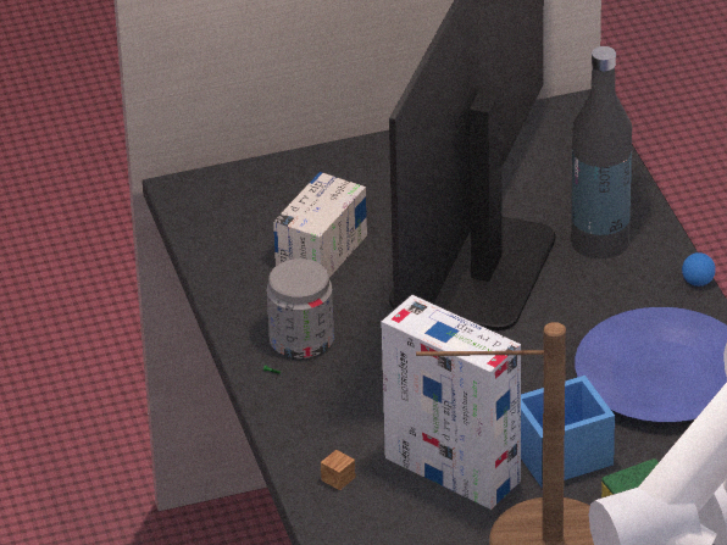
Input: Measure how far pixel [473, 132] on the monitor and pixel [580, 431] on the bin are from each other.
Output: 1.4 feet
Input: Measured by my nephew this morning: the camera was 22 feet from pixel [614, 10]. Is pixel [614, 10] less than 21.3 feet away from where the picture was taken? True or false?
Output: false
